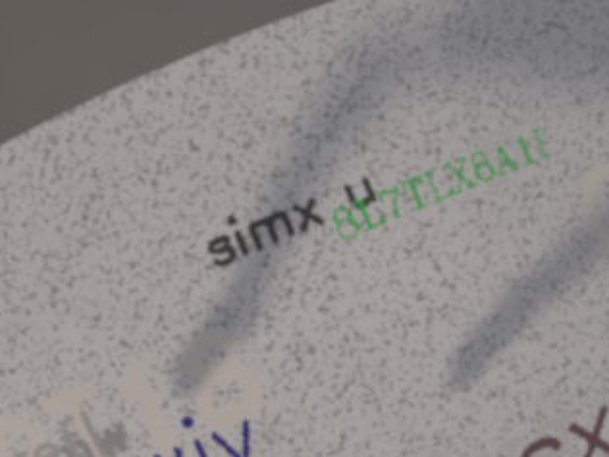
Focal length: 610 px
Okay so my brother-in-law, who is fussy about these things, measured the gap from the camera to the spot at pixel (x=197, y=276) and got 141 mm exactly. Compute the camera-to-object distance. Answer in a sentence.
The distance between the lens and the spot at pixel (x=197, y=276) is 141 mm.
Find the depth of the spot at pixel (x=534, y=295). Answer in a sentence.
The camera depth at the spot at pixel (x=534, y=295) is 147 mm.
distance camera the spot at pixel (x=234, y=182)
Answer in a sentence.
The spot at pixel (x=234, y=182) has a depth from the camera of 143 mm.
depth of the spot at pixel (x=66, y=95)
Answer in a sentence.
The distance between the lens and the spot at pixel (x=66, y=95) is 142 mm.
